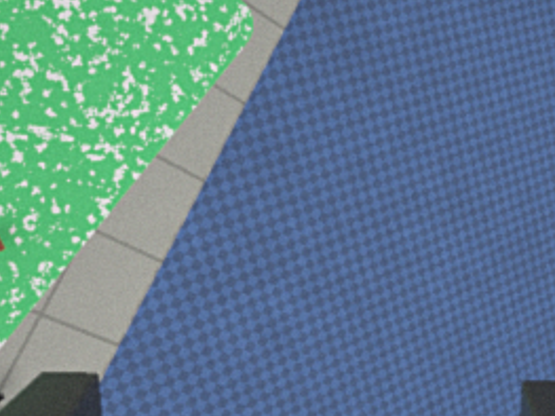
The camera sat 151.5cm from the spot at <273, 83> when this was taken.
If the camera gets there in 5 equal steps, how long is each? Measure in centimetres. 30.3
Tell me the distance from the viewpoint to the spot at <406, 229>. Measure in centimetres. 166.1
